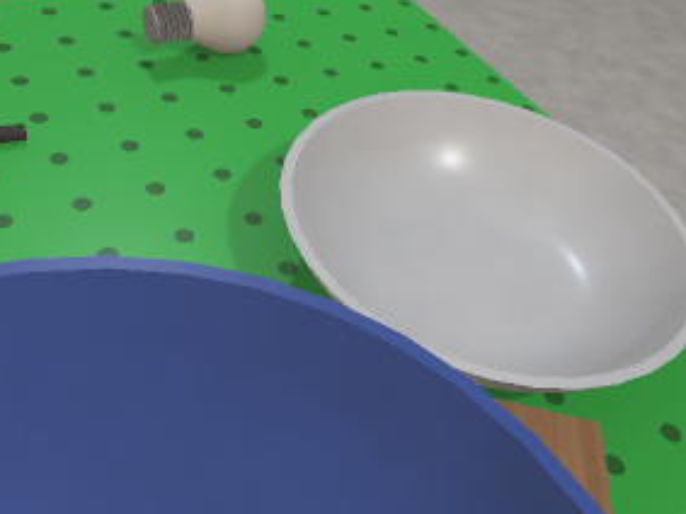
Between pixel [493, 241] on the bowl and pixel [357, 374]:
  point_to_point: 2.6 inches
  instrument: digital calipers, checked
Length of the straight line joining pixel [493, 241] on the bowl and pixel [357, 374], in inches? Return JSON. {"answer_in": 2.6}
